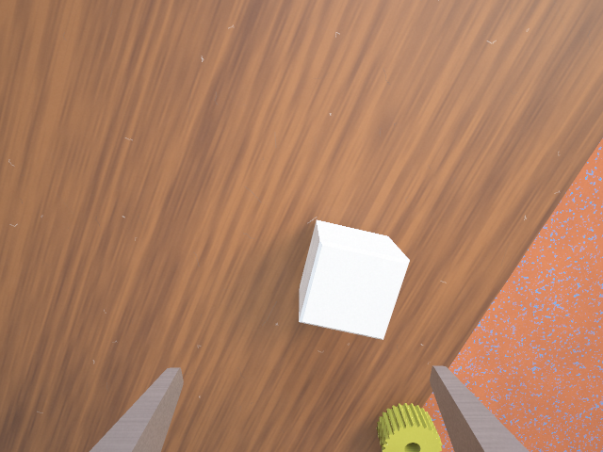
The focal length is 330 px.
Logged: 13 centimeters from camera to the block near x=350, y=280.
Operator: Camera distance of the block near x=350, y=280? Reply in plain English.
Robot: That's given as 13 centimeters.
